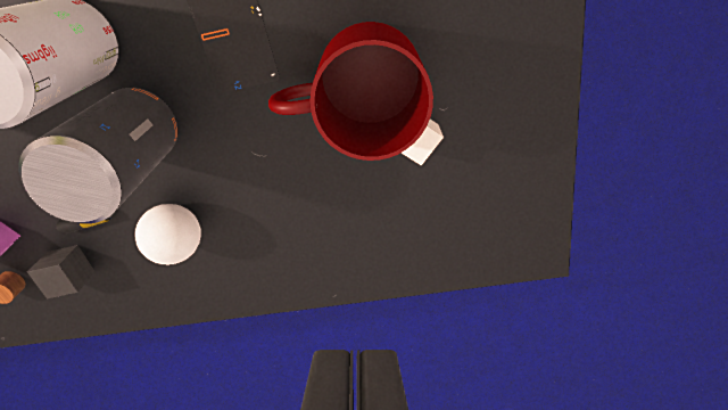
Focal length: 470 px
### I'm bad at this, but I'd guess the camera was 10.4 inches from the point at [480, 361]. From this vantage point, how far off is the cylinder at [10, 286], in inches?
About 19.3 inches

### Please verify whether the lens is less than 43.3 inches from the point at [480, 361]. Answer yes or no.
No

